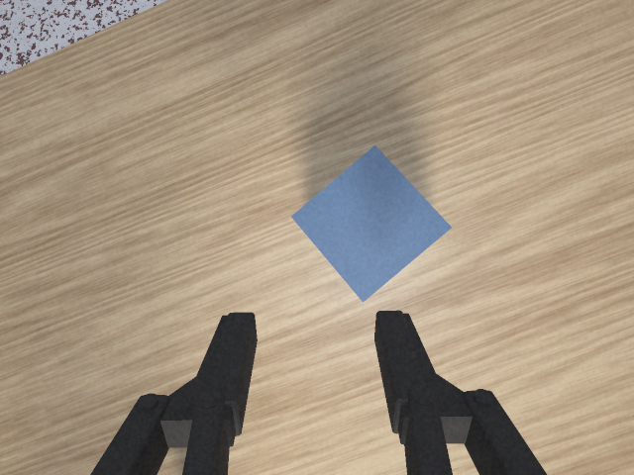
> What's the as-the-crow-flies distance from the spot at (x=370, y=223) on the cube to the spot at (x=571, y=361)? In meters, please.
0.126 meters
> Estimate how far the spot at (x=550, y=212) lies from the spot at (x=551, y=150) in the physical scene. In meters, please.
0.033 meters
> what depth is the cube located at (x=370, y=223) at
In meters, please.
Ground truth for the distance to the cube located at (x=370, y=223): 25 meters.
It looks closer to 0.171 meters, so I'd double-check that 25 meters.
